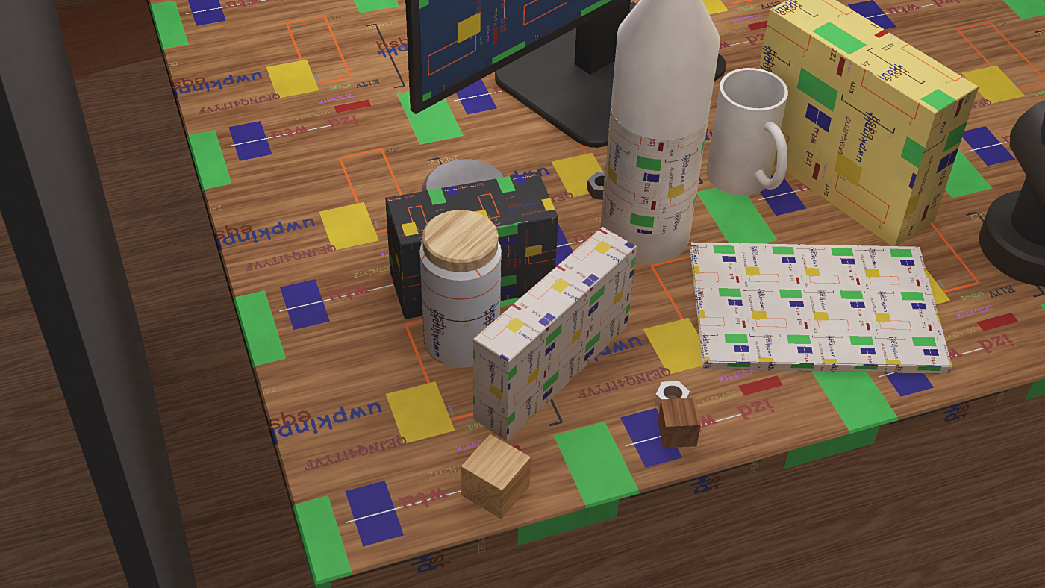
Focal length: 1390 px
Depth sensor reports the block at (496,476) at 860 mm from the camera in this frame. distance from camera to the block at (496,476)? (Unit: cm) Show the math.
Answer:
Depth ≈ 86.0 cm (given)
There's nothing to calculate: the depth is 86.0 cm.
